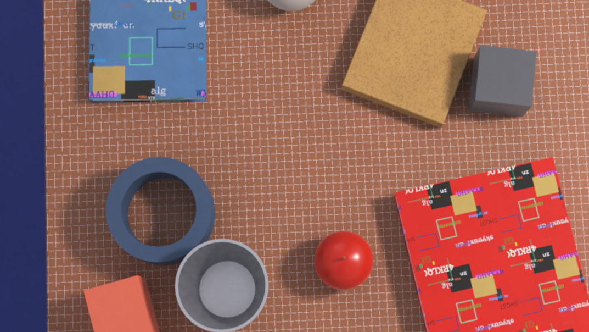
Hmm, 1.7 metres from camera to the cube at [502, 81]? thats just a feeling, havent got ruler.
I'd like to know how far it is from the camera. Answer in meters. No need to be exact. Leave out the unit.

1.3

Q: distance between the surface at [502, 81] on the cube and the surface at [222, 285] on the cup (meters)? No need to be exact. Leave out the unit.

0.4

